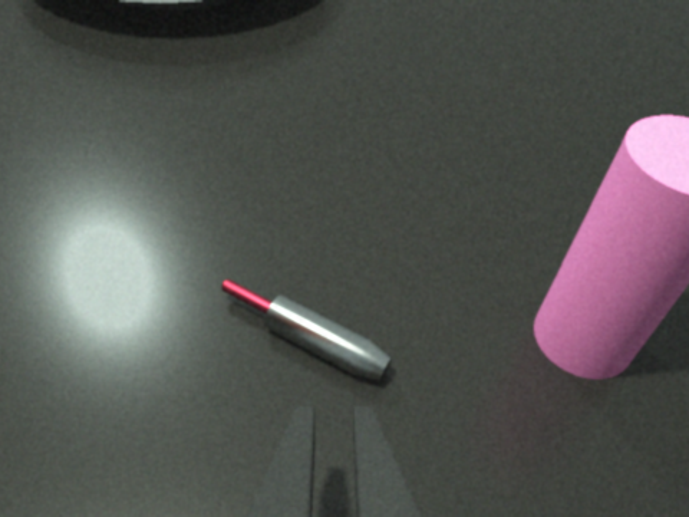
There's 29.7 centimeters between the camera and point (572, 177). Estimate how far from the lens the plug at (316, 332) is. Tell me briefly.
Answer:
The plug at (316, 332) is at a depth of 21.4 centimeters.
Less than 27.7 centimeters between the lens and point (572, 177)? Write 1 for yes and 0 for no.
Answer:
0
